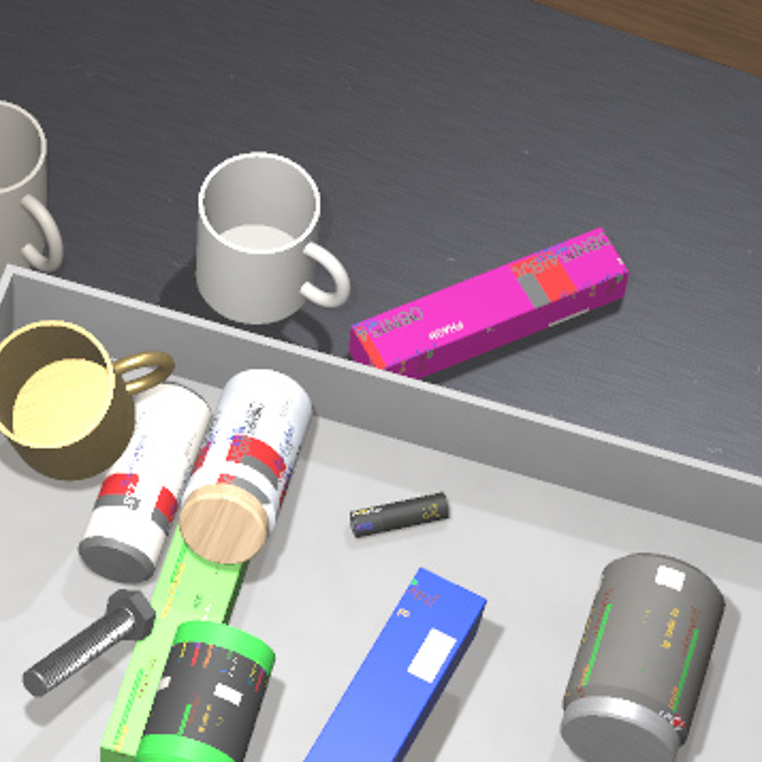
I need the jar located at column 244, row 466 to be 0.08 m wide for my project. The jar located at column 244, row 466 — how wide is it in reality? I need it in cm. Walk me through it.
Distance from the camera ≈ 290.4 cm
Edges: (201, 451), (289, 482)
Apparent span = √((289 - 201)² + (482 - 451)²) = 93 px
Focal length ≈ 4440 px
Actual span = distance from the camera · apparent span / focal length = 290.4 · 93 / 4440 = 6.1 cm
